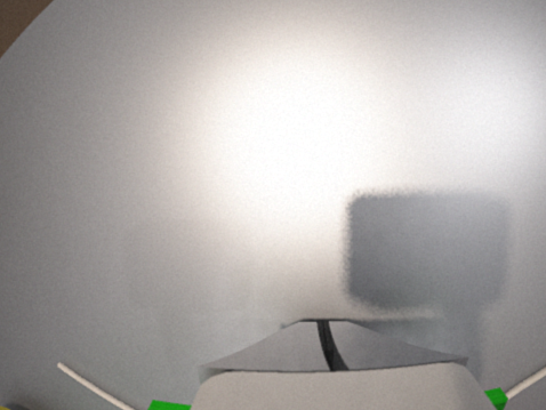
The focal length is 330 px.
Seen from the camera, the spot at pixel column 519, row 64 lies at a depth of 9.4 centimetres.
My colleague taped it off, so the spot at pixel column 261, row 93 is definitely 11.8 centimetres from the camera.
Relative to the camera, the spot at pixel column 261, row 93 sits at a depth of 11.8 centimetres.
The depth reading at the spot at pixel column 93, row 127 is 13.7 centimetres.
